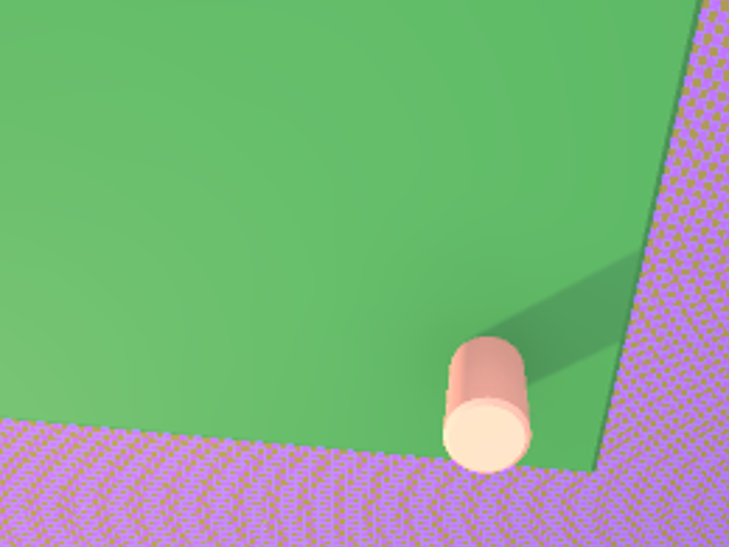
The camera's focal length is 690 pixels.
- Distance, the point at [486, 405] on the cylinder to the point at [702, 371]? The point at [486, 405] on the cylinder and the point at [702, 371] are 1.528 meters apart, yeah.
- 1.528 meters
